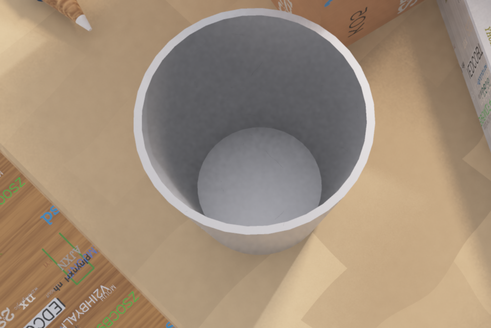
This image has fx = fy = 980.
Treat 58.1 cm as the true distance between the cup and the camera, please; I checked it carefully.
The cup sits 58.1 cm from the camera.
